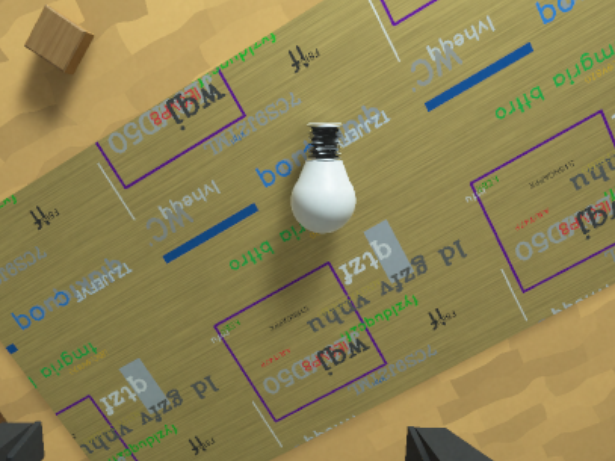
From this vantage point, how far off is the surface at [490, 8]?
It's roughly 17 inches from the lens.

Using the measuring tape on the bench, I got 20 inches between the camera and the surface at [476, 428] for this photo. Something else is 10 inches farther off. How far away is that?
It works out to 30 inches.

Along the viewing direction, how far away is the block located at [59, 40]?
16 inches from the camera.

